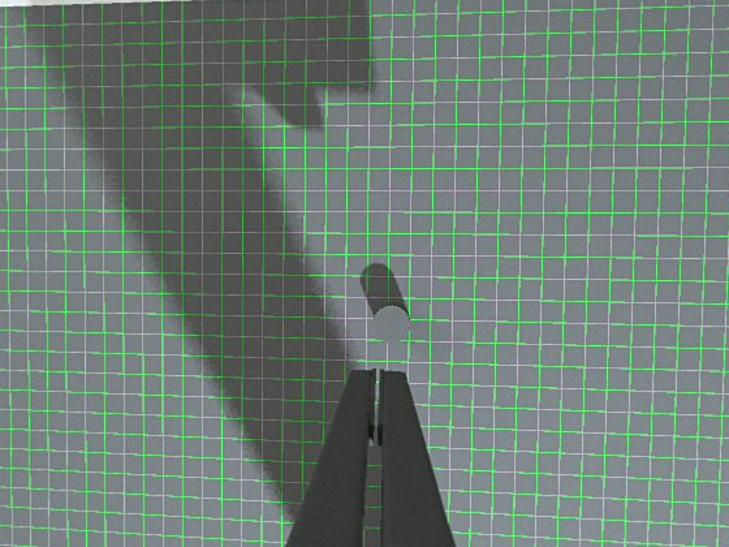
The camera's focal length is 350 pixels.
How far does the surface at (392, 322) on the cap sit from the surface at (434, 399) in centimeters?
6.8 cm

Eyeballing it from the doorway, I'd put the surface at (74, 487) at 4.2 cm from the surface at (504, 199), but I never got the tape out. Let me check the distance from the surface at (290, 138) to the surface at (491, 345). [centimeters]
19.5 cm

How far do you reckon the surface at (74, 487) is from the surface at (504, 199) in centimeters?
36.7 cm

